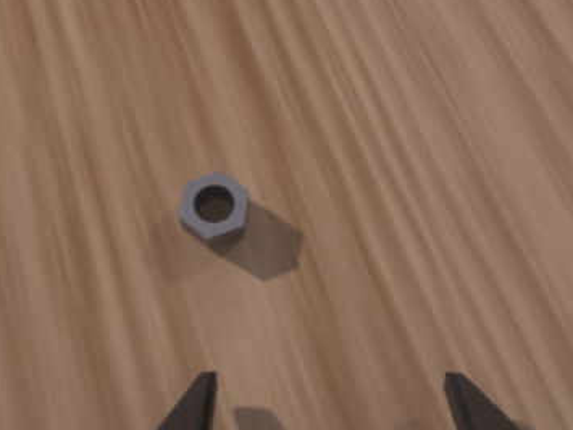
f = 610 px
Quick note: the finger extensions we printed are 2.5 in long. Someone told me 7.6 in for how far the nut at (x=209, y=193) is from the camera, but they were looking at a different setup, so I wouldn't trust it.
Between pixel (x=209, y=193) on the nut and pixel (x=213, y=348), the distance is 1.5 in.
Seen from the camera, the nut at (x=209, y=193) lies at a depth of 6.1 in.
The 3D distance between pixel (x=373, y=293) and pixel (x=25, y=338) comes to 3.3 in.
